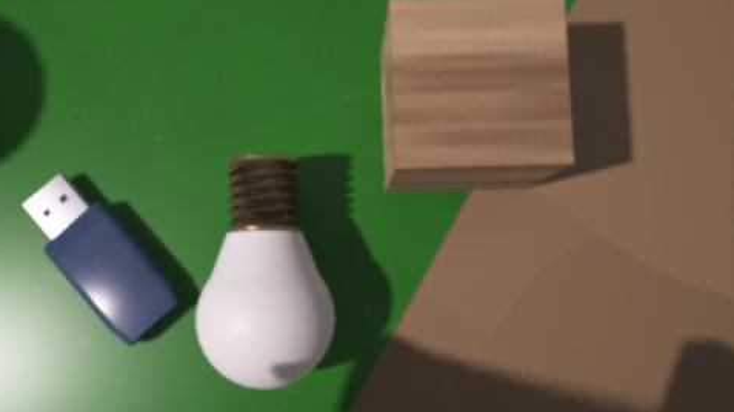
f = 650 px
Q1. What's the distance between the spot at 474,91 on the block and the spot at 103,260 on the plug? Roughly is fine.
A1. Around 9 centimetres.

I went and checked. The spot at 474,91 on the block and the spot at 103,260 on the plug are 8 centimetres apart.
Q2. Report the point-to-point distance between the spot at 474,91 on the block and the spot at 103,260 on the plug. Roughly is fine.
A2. 8 centimetres.

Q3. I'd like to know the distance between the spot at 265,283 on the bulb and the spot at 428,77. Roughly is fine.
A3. Around 5 centimetres.

